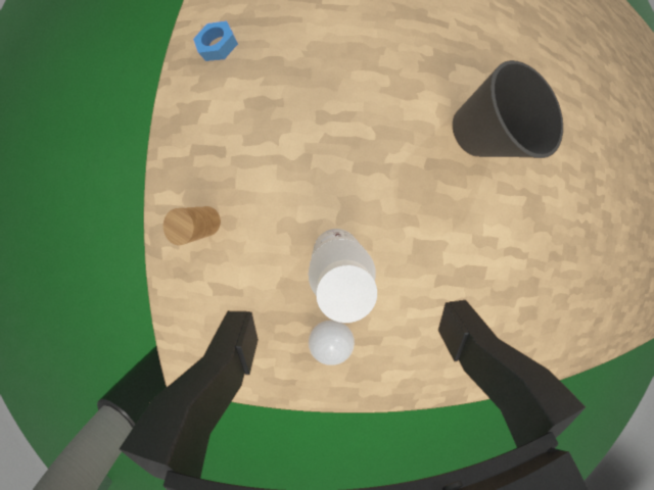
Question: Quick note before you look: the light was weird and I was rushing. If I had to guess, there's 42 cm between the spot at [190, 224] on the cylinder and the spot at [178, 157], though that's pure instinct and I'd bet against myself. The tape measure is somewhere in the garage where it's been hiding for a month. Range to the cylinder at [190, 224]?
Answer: 18.4 cm

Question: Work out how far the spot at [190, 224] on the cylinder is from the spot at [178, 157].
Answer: 9.6 cm

